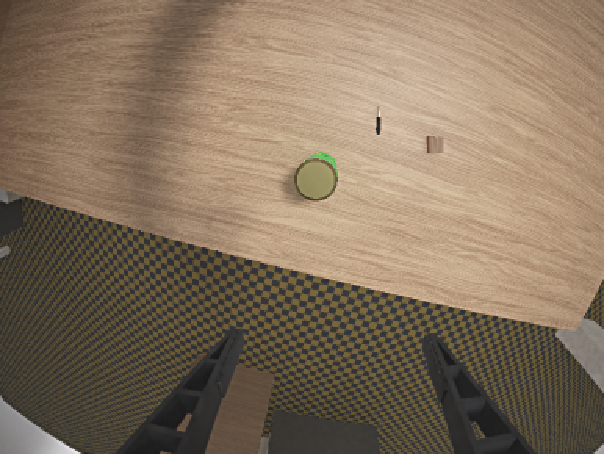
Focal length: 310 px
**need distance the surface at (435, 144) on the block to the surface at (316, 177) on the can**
8.7 inches.

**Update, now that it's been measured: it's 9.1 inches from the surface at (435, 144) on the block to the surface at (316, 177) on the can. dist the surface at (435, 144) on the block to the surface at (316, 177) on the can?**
9.1 inches.

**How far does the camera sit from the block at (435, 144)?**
18.5 inches.

